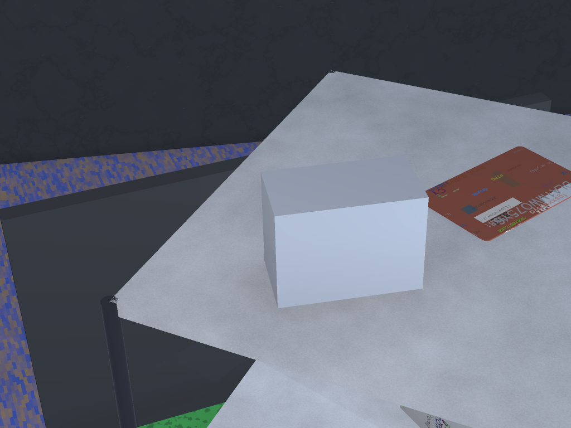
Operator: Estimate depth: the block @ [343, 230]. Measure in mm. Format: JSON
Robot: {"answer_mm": 467}
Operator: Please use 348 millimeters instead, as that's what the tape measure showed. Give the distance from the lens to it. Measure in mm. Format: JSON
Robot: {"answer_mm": 348}
